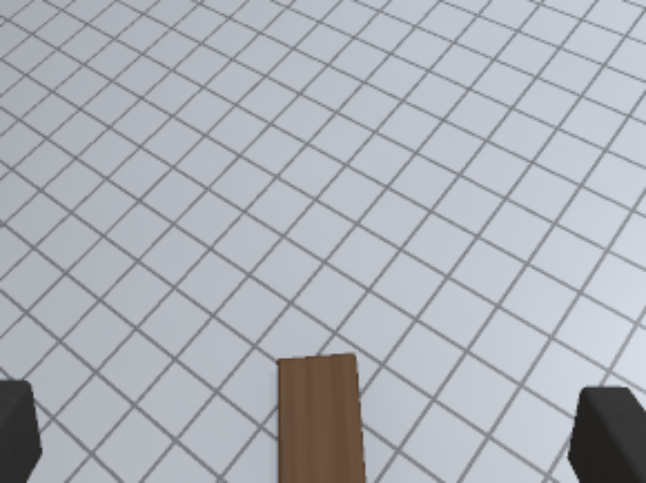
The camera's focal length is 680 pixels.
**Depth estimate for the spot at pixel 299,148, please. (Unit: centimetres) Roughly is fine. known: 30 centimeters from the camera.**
30 centimeters.

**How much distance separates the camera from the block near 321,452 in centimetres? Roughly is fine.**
22 centimeters.

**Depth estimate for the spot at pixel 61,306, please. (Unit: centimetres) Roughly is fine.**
27 centimeters.

